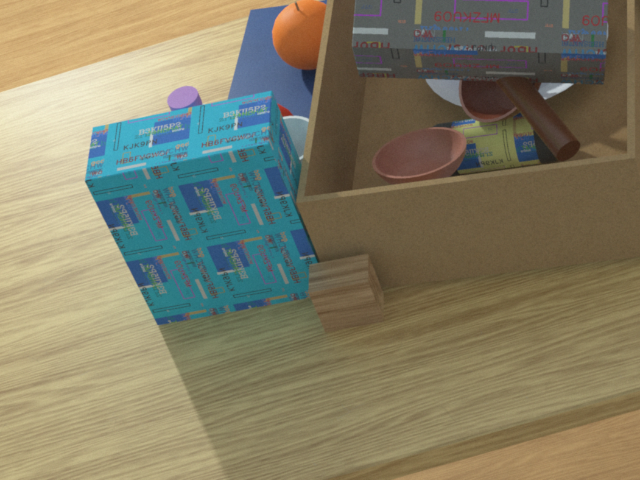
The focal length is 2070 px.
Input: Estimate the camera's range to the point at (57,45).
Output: About 11 feet from the camera.
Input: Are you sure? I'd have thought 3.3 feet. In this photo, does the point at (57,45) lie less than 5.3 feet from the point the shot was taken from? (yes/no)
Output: No.
